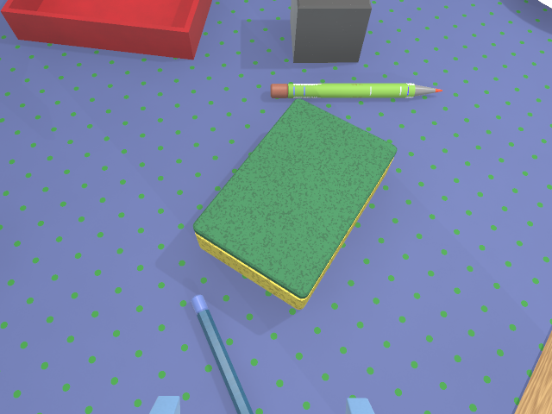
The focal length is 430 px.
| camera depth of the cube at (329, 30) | 30.3cm. |
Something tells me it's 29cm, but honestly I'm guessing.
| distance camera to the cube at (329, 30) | 30.3cm. |
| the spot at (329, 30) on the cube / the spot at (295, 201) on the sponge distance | 14cm. |
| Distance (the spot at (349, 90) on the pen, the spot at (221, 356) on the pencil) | 20cm. |
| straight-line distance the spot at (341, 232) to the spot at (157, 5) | 25.6cm. |
